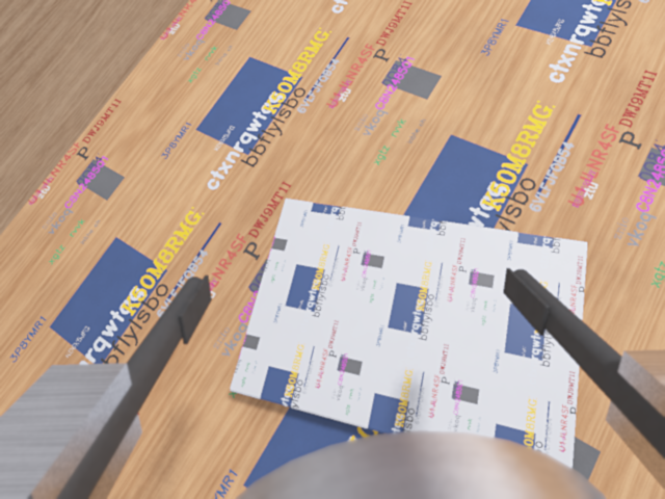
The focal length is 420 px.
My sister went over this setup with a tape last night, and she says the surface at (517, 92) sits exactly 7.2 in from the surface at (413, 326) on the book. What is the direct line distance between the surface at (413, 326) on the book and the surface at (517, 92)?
7.2 in
